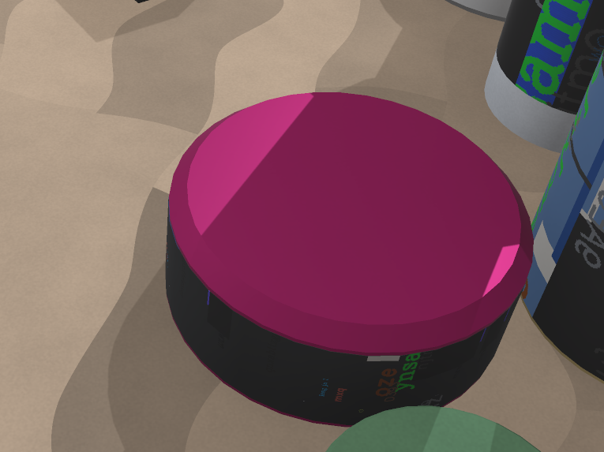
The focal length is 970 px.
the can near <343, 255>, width 0.08 meters
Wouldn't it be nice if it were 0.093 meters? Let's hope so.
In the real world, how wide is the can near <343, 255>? 0.08 meters
